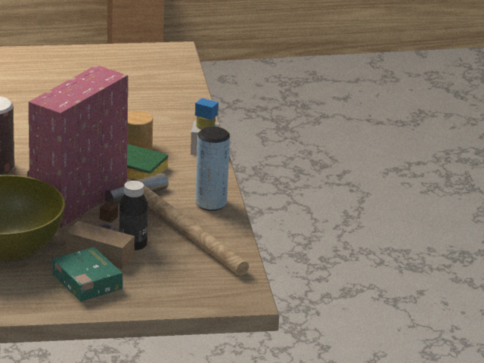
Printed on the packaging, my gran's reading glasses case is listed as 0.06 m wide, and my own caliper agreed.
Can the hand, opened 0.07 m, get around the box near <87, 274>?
No.
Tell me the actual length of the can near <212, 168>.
0.14 m or so.
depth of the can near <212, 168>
Maybe 2.93 m.
